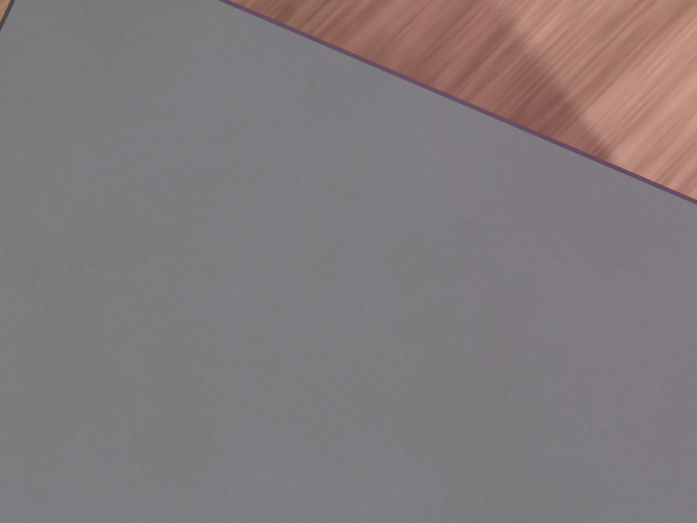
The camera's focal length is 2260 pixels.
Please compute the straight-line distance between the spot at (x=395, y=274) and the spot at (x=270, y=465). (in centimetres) Approx. 3 cm
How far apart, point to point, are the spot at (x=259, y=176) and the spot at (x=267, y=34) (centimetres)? Approx. 1.9 cm
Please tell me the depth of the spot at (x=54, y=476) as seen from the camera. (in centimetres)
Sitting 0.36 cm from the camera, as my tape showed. Roughly 29.5 cm. The 0.36 cm figure must have the wrong number or unit.
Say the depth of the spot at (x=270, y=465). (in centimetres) Approx. 29.5 cm
